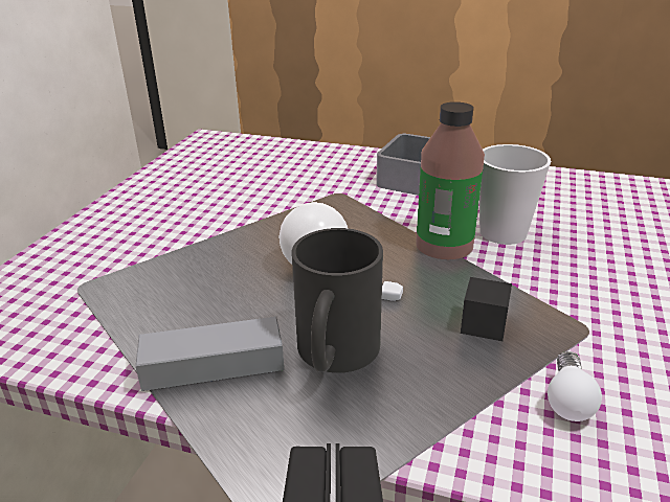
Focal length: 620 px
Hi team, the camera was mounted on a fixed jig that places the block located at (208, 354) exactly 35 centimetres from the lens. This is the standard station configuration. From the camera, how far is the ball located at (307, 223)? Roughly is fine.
43 centimetres
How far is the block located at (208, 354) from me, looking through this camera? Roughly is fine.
35 centimetres
